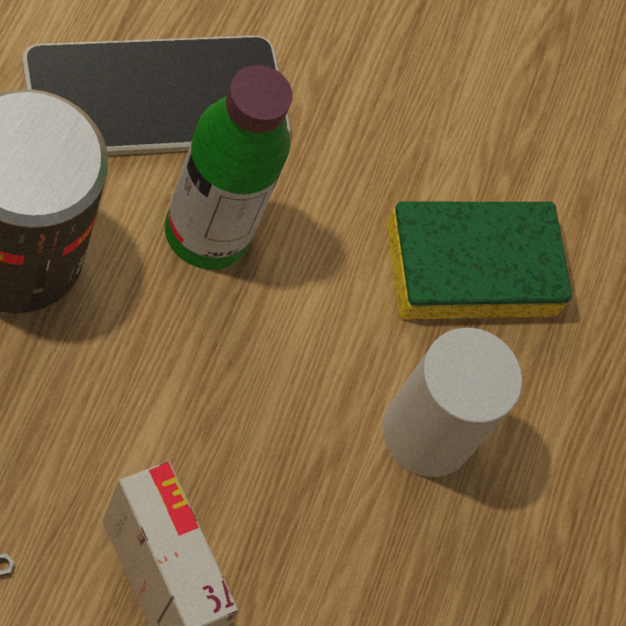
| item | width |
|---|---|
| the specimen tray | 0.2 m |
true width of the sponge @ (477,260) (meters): 0.065
